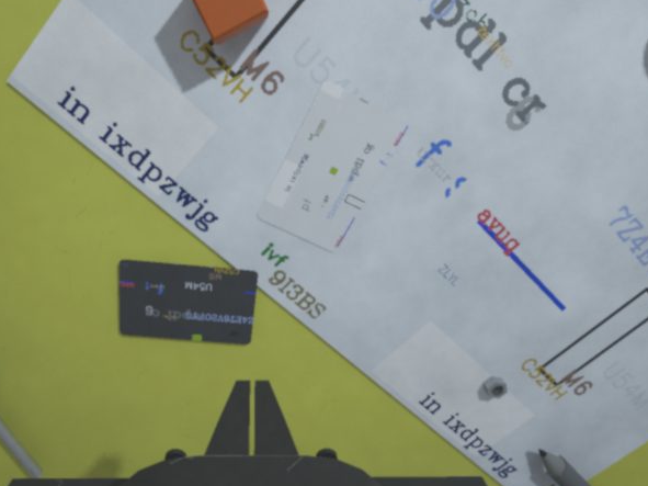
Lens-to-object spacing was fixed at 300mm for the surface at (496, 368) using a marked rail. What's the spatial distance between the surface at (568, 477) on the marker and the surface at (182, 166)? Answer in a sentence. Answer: A straight line from the surface at (568, 477) on the marker to the surface at (182, 166) would be 324mm long.
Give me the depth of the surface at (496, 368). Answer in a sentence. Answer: The camera sees the surface at (496, 368) at a depth of 300mm.
